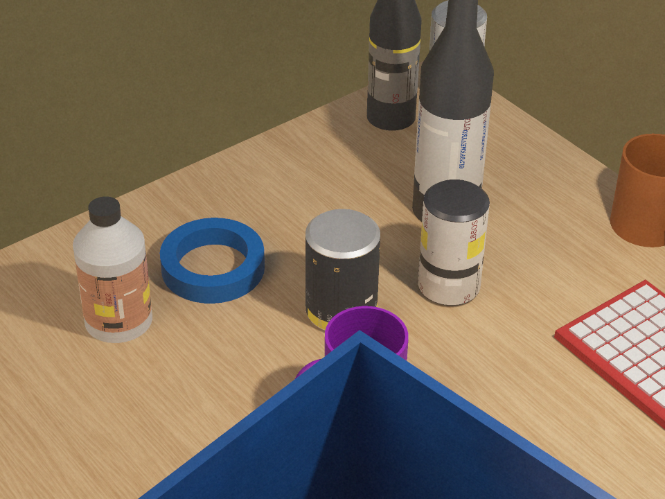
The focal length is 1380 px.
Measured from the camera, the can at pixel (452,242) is 1.38 metres away.
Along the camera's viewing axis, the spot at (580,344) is 1.38 metres out.
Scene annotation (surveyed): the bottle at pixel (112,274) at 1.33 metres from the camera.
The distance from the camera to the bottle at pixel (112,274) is 1.33 metres.
